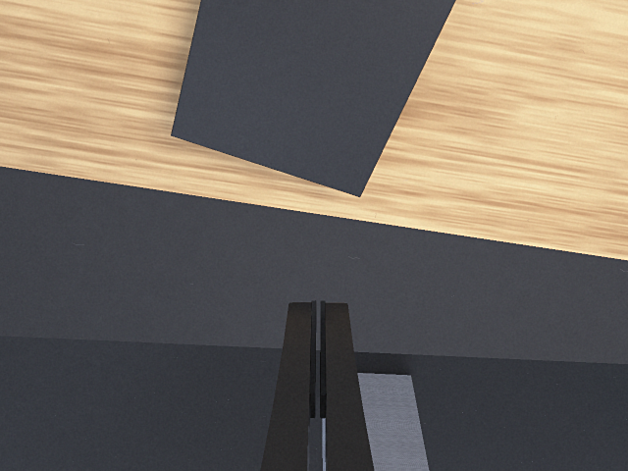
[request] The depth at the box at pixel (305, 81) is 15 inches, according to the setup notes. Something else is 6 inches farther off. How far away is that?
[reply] 21 inches
